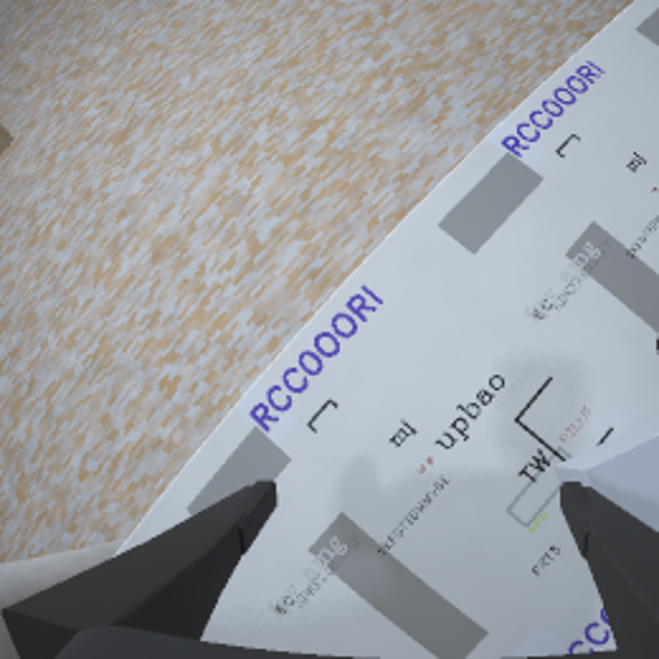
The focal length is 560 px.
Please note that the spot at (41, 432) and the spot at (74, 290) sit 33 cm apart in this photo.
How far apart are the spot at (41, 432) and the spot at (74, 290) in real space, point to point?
33 cm.
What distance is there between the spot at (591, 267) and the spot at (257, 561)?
Approximately 25 cm.
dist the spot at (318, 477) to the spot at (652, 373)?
Approximately 19.2 cm.
